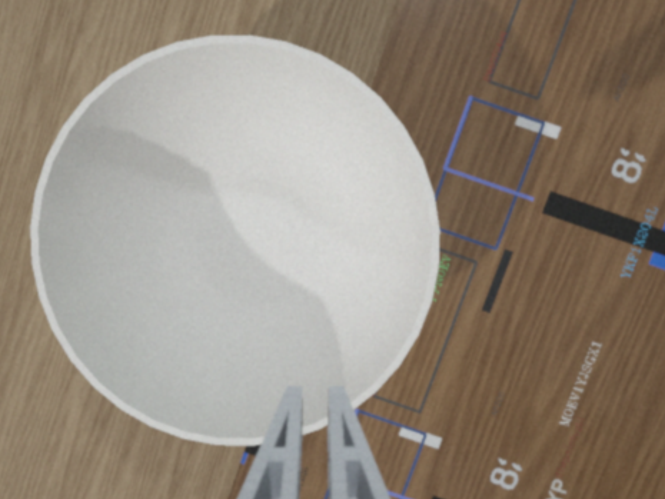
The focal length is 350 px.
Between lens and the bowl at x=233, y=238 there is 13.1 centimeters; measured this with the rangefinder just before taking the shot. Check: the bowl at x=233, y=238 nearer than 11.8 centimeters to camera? no
